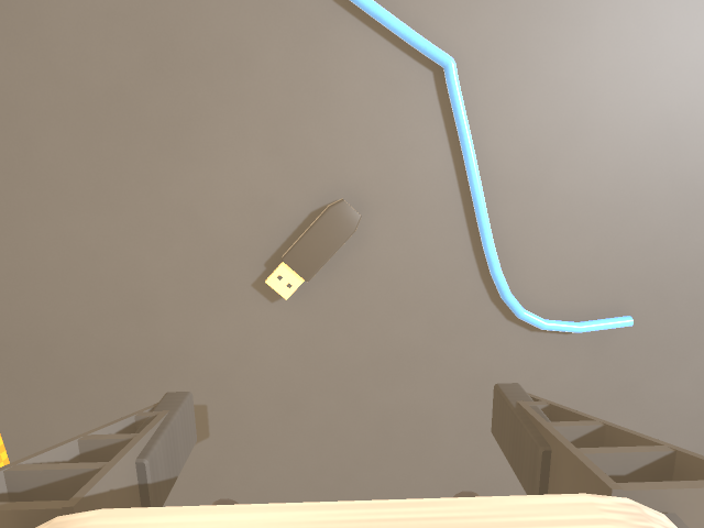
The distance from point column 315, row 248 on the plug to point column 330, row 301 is 28 millimeters.
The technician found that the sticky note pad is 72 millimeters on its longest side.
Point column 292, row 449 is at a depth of 213 millimeters.
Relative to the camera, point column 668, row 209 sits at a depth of 199 millimeters.
